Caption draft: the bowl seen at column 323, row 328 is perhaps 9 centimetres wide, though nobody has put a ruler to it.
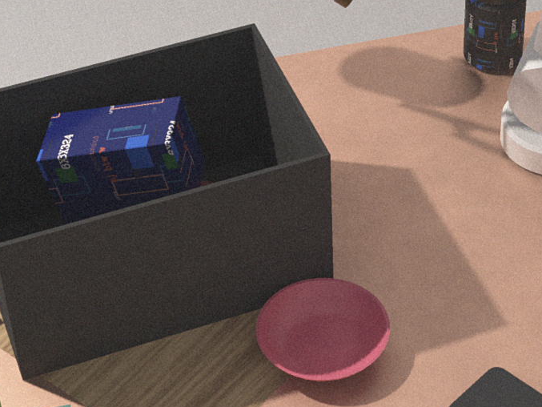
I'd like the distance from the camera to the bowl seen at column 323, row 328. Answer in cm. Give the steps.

True span ≈ 12.0 cm
Edges: (256, 329), (389, 329)
Span in the image = 389 - 256 = 133 px
Focal length ≈ 1710 px
Depth = focal length × true span / span in the image = 1710 × 12.0 / 133 = 154.3 cm
